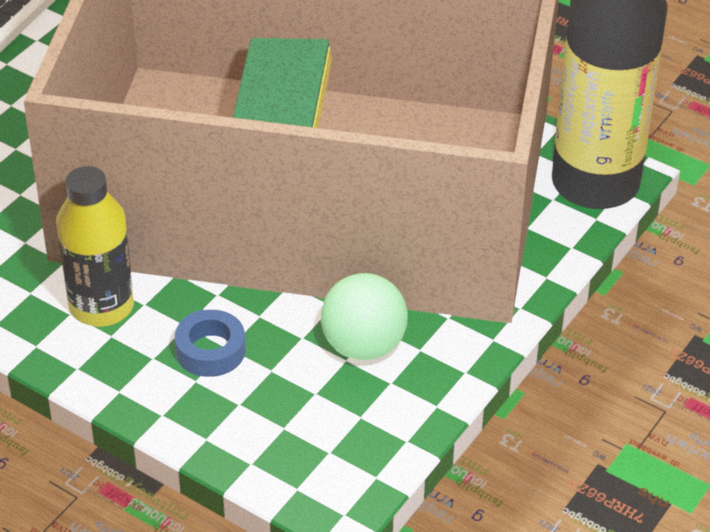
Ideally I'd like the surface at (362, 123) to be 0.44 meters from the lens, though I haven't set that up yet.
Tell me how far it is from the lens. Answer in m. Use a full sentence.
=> Along the camera's viewing axis, the surface at (362, 123) is 1.68 meters out.
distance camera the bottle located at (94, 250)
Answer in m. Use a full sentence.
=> Seen from the camera, the bottle located at (94, 250) lies at a depth of 1.45 meters.
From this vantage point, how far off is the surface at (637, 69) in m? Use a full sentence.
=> The z-distance from the camera to the surface at (637, 69) is 1.5 meters.
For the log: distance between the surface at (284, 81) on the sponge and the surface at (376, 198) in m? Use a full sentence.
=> Measured point to point, the surface at (284, 81) on the sponge and the surface at (376, 198) are 0.19 meters apart.
